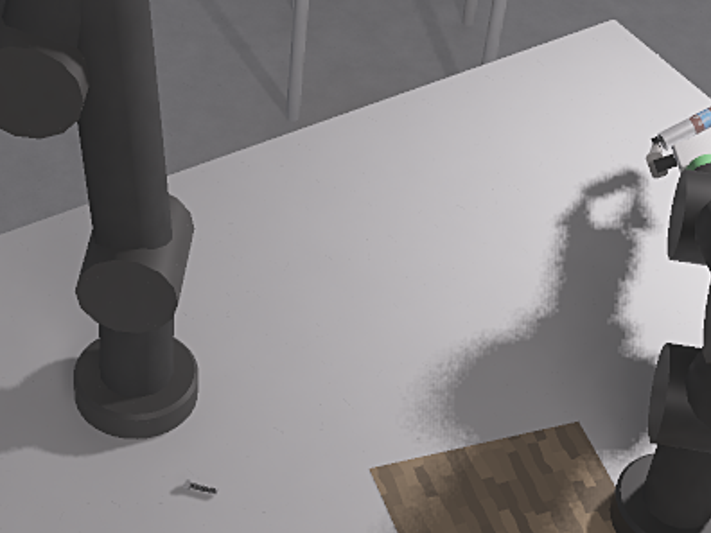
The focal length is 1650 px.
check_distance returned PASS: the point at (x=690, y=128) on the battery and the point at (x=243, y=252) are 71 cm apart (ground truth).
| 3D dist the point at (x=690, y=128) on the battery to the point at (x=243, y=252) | 71 cm |
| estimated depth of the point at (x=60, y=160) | 450 cm |
